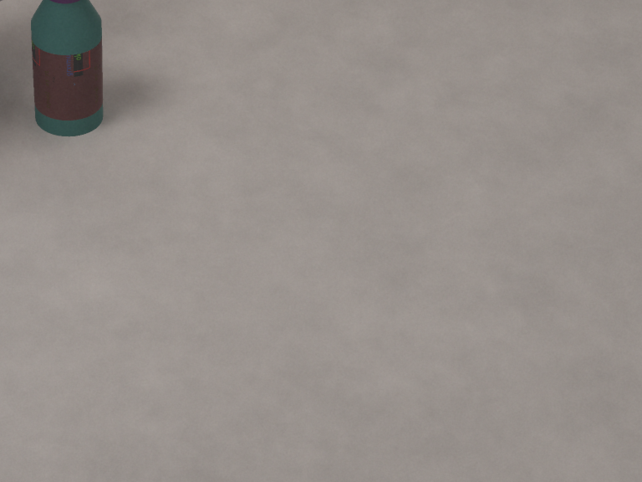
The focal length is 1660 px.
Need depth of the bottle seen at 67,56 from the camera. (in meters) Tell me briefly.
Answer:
About 1.202 meters from the camera.
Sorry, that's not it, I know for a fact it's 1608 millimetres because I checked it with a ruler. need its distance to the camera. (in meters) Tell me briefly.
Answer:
The camera is 1.608 meters from the bottle seen at 67,56.
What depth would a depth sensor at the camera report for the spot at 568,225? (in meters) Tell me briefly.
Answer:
Depth: 1.614 meters.
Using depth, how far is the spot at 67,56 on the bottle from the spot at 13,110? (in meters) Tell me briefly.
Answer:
0.122 meters
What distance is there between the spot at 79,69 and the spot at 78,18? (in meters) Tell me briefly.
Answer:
Straight line: 0.054 meters.
